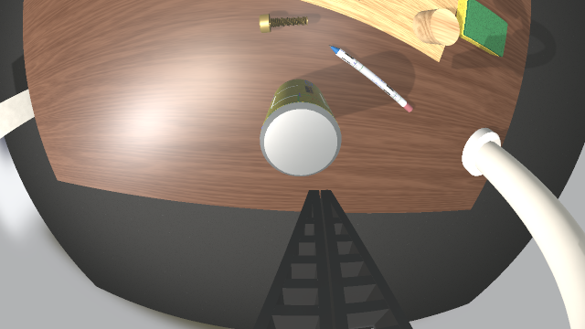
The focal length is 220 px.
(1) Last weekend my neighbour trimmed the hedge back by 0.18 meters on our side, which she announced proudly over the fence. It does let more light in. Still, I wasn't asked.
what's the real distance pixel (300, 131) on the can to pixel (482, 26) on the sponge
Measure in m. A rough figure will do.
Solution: Close to 0.3 meters.
